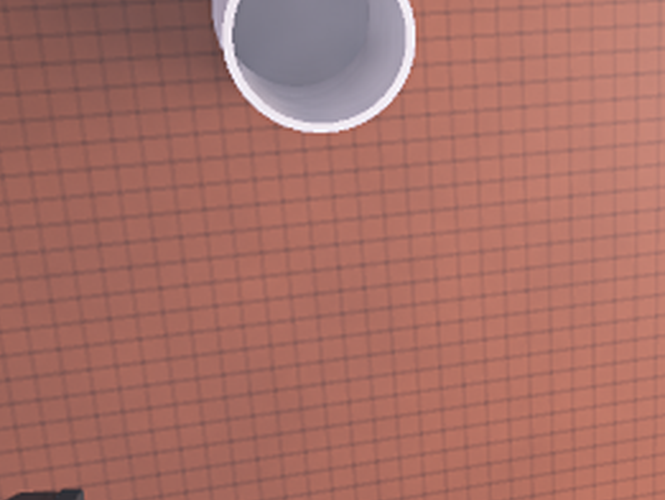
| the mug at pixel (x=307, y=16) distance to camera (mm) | 476 |
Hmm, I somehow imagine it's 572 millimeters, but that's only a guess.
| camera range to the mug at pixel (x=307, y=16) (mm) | 476 |
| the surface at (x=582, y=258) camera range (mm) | 528 |
